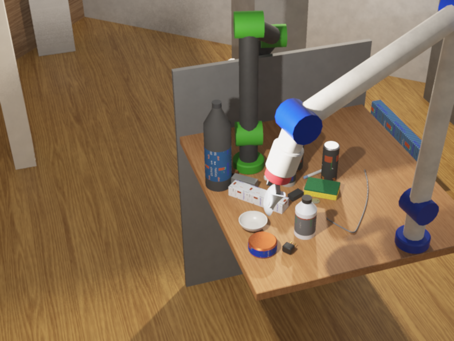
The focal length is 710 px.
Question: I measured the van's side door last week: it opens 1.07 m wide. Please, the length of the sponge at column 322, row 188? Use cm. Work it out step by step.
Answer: Distance from the camera ≈ 227.1 cm
Endpoints: (305, 185), (338, 191)
Span in pixels = √((338 − 305)² + (191 − 185)²) = 34 px
True span = distance from the camera × span in pixels ÷ focal length = 227.1 × 34 ÷ 710 = 10.9 cm
